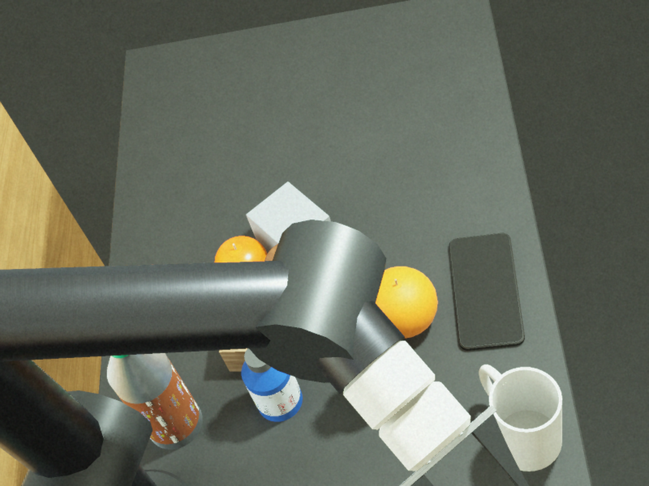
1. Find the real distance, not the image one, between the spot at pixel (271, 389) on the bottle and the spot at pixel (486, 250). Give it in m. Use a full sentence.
In the real scene, the spot at pixel (271, 389) on the bottle and the spot at pixel (486, 250) are separated by 0.324 meters, point to point.
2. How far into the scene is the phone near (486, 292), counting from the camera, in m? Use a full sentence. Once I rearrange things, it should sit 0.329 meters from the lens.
Along the camera's viewing axis, the phone near (486, 292) is 1.247 meters out.
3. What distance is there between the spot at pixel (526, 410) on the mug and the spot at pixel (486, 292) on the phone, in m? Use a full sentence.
From the spot at pixel (526, 410) on the mug to the spot at pixel (486, 292) on the phone it is 0.157 meters.
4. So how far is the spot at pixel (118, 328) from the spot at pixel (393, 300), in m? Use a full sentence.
Measured point to point, the spot at pixel (118, 328) and the spot at pixel (393, 300) are 0.441 meters apart.
